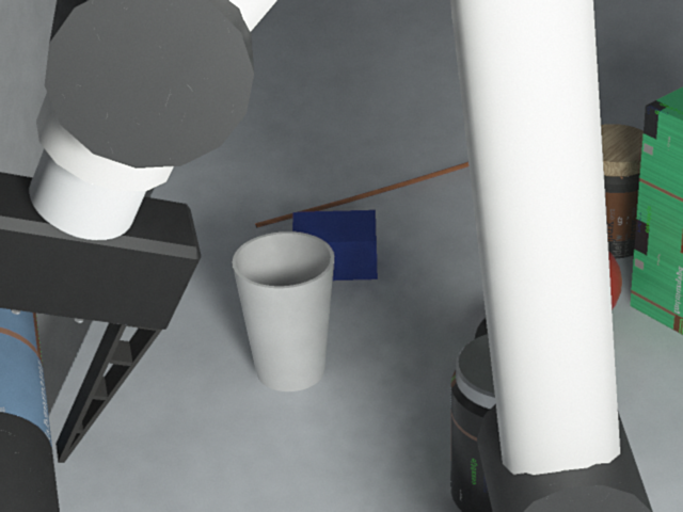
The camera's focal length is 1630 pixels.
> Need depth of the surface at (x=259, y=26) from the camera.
1961 mm
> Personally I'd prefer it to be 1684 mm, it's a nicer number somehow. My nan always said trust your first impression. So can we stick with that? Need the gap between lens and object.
1961 mm
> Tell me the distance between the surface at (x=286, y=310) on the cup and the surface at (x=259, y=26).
729 mm
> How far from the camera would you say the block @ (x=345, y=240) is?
1480 mm
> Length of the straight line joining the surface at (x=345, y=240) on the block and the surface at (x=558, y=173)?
667 mm
